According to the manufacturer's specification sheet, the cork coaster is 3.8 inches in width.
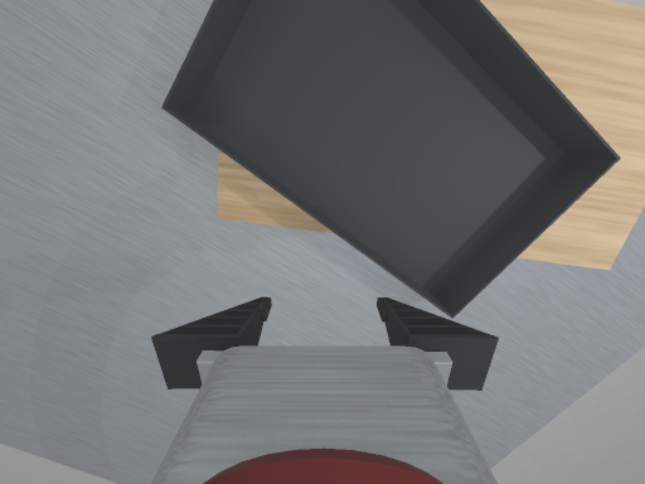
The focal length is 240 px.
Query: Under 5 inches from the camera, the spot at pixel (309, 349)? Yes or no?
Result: yes
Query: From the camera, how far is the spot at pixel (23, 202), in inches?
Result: Its depth is about 9.6 inches.
